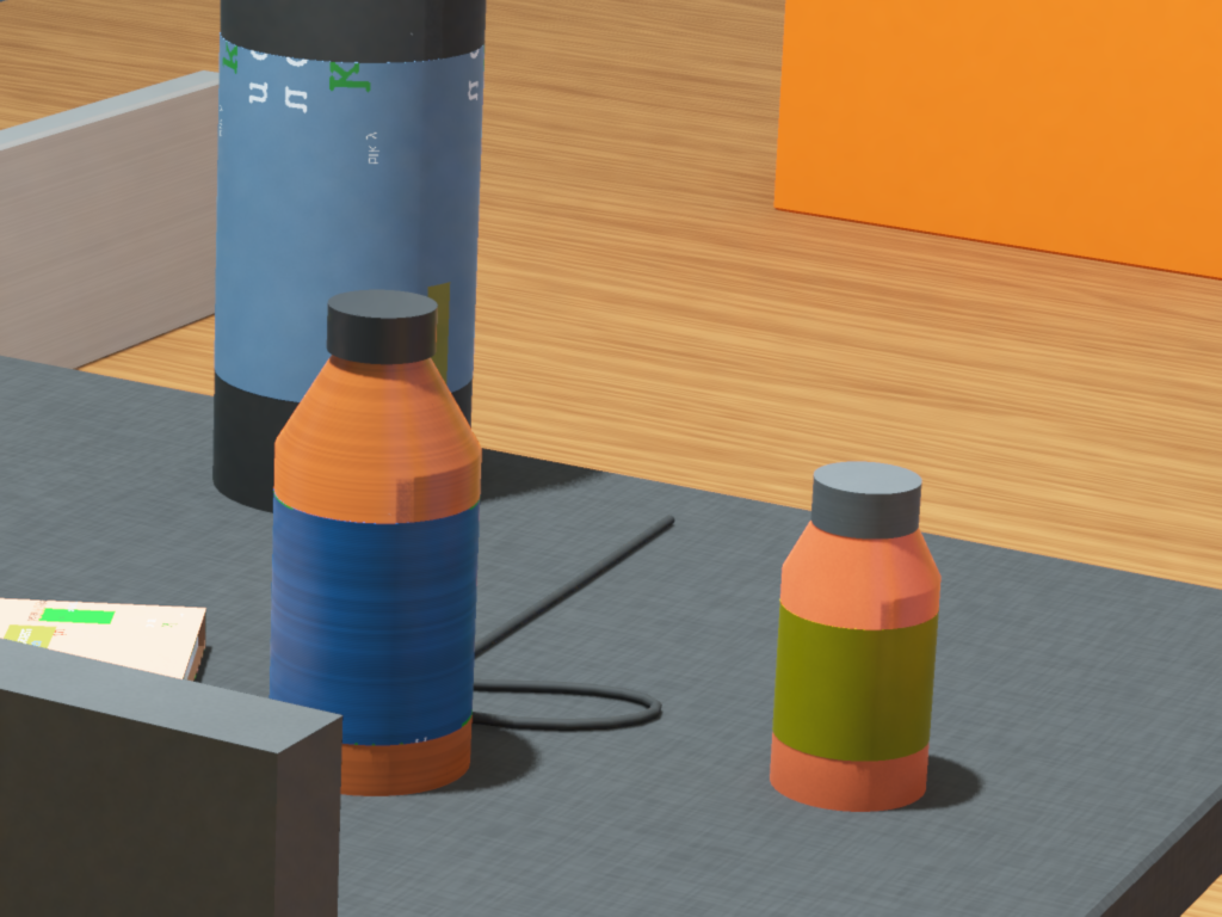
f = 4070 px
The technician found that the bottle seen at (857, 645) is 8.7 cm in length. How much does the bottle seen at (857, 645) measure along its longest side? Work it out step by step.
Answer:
Real span = 8.7 cm, as given
There's nothing to calculate: the length is 8.7 cm.
